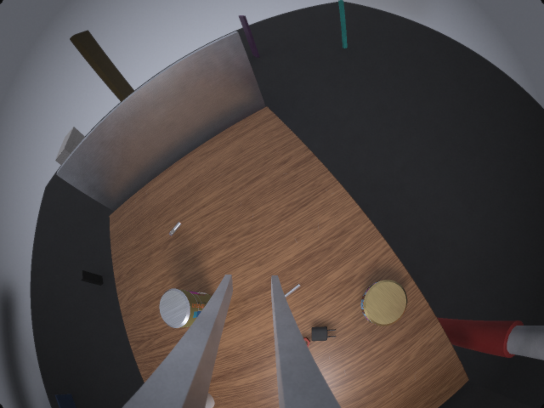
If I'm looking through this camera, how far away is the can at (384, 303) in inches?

Approx. 11.8 inches.

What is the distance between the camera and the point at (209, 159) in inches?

Approx. 23.4 inches.

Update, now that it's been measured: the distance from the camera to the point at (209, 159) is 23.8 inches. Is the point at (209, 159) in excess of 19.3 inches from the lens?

Yes.

